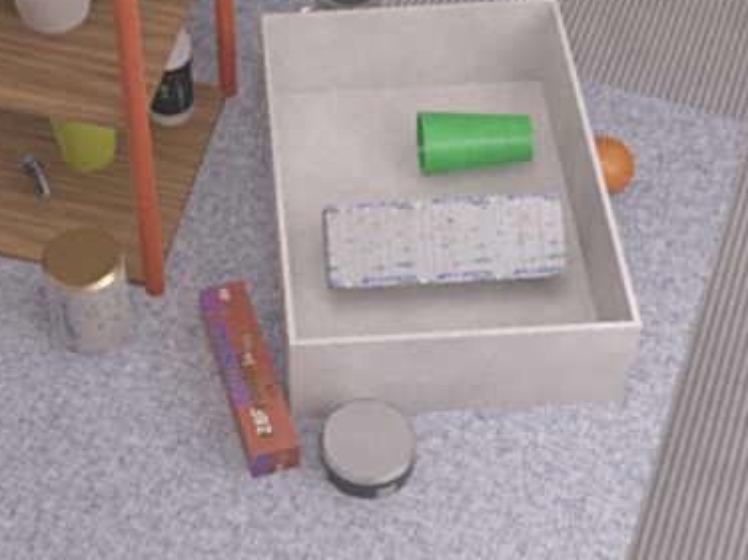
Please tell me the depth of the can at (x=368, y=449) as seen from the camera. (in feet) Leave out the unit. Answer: 4.7
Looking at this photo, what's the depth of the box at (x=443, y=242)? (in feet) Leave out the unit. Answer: 5
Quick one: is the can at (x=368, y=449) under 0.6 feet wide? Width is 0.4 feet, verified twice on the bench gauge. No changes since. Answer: Yep.
